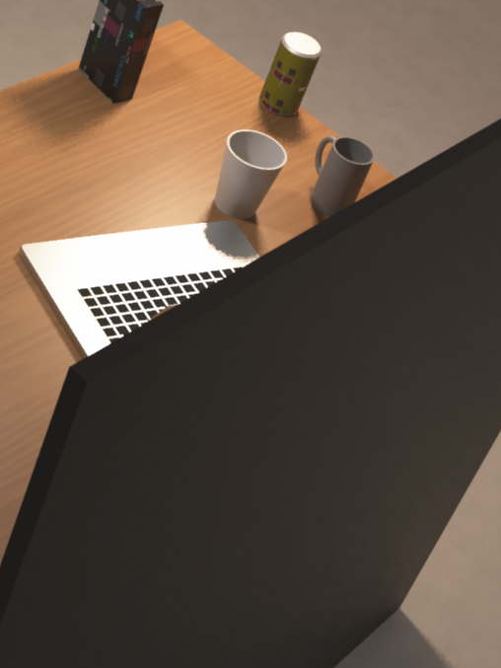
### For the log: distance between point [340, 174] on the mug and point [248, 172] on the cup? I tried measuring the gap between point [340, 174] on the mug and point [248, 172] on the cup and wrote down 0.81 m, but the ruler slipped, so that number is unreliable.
0.17 m

